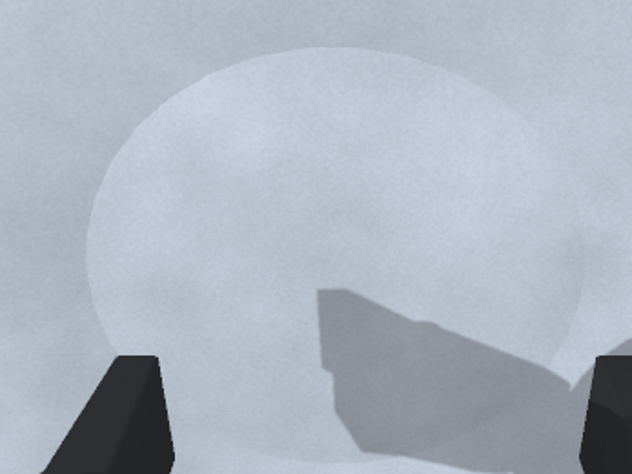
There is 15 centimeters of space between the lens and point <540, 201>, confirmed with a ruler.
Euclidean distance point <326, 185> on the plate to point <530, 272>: 5 centimeters
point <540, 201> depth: 15 centimeters
